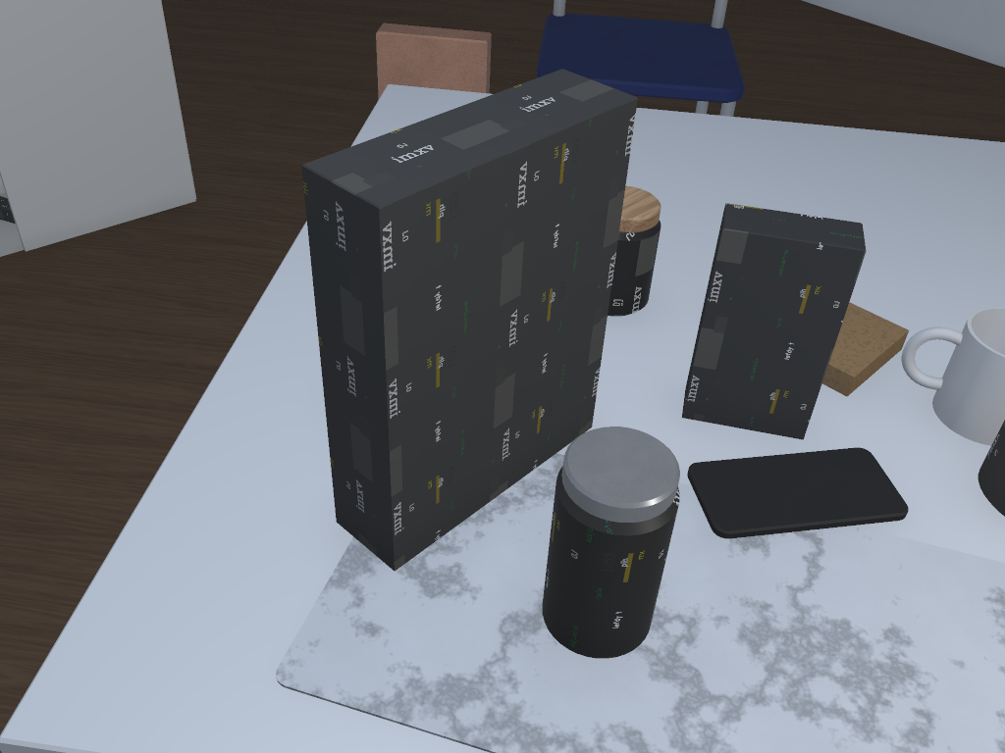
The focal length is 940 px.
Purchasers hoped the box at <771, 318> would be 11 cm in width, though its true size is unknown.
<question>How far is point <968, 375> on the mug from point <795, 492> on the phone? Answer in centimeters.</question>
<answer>17.9 cm</answer>
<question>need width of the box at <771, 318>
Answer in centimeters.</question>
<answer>9.7 cm</answer>
